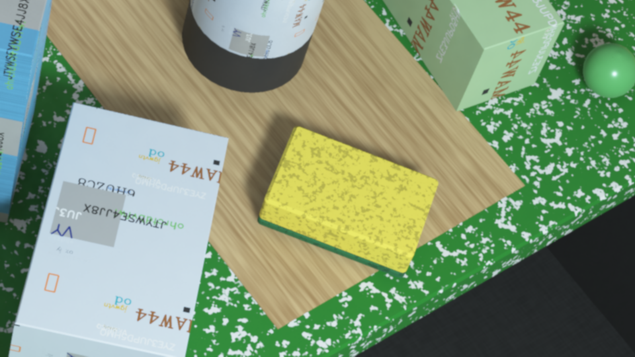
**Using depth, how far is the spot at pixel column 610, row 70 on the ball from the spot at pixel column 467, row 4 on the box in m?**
0.12

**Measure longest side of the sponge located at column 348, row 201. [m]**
0.1

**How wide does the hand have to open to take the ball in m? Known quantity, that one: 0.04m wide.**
0.04

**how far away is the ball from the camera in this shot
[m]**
1.45

